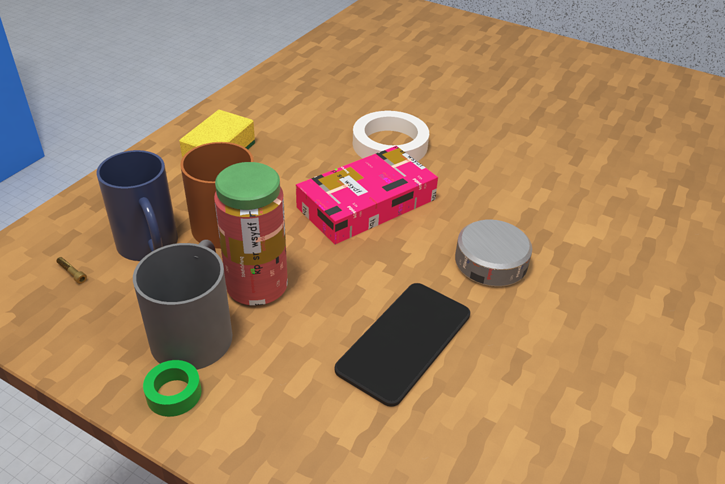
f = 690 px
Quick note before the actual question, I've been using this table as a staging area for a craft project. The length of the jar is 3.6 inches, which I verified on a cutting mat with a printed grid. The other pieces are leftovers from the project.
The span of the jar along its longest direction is 3.6 inches.
